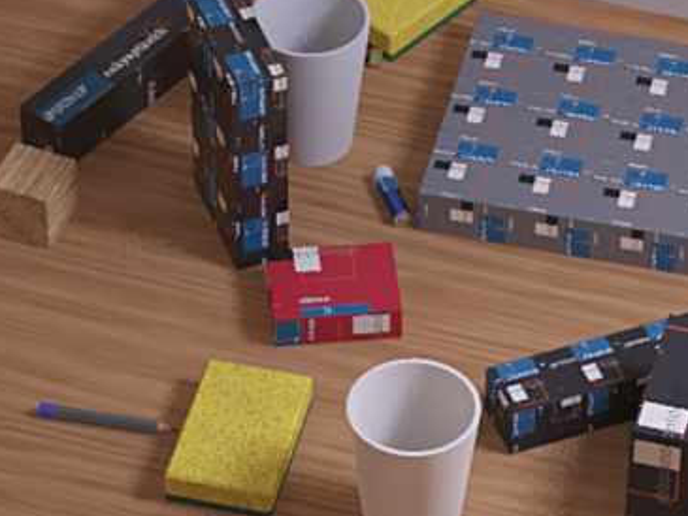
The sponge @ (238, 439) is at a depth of 9 ft.
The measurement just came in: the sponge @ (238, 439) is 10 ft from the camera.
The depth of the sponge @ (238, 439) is 10 ft.
